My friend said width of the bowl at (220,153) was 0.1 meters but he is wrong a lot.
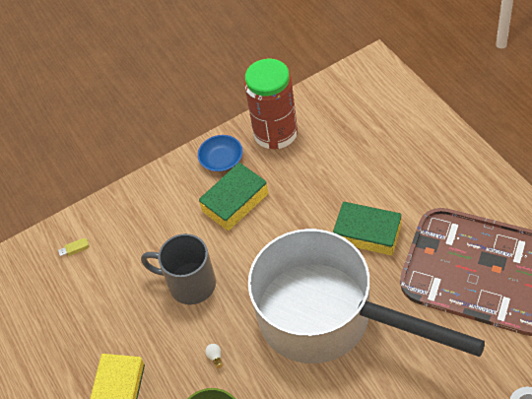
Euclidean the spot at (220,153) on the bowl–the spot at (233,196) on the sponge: 0.12 meters
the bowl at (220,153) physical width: 0.07 meters
